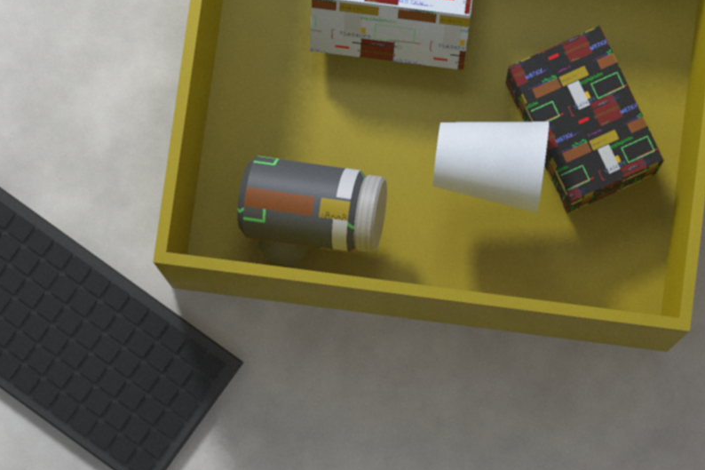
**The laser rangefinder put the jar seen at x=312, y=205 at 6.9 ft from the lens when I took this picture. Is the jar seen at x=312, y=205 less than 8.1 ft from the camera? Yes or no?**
Yes.

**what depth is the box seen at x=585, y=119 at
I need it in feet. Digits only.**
7

